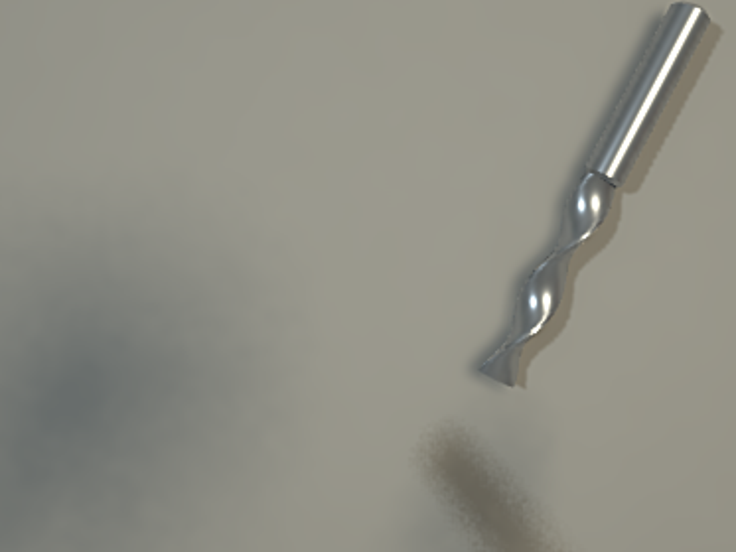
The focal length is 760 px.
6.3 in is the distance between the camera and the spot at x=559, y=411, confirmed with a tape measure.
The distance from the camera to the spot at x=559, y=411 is 6.3 in.
